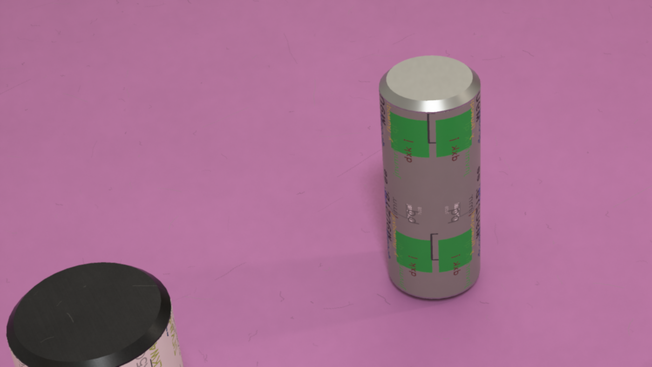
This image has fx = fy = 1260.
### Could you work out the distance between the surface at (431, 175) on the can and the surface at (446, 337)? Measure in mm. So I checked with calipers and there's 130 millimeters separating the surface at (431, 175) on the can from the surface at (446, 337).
130 millimeters

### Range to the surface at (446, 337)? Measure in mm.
The camera is 949 millimeters from the surface at (446, 337).

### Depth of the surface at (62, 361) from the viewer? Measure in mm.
It's 738 millimeters away.

